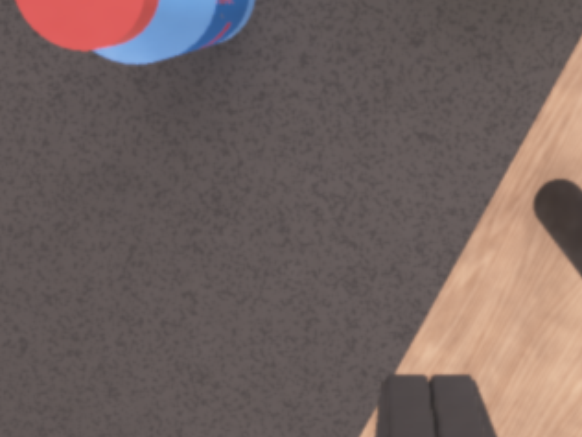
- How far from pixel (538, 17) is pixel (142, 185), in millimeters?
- Approximately 175 millimeters
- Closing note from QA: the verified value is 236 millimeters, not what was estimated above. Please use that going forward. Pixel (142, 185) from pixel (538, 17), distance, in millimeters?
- 236 millimeters
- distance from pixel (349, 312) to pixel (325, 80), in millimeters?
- Approximately 136 millimeters
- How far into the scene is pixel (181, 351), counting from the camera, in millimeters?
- Approximately 460 millimeters
